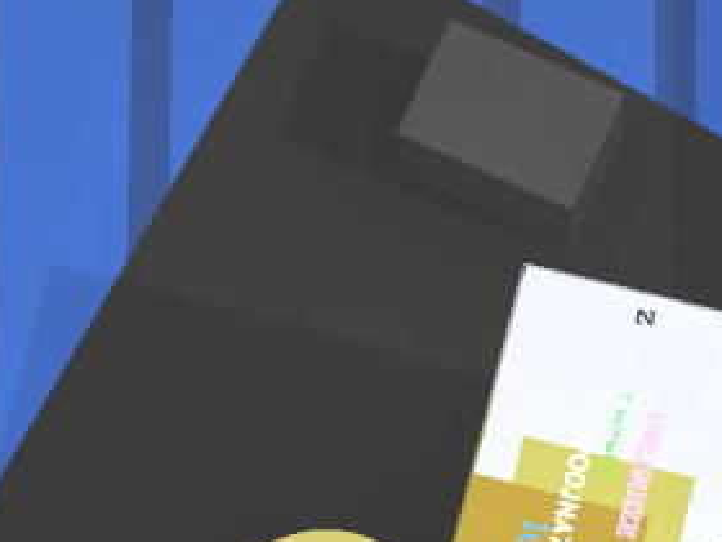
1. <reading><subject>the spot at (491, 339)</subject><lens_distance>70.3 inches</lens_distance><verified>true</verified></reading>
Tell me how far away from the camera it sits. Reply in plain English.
The camera is 70.3 inches from the spot at (491, 339).
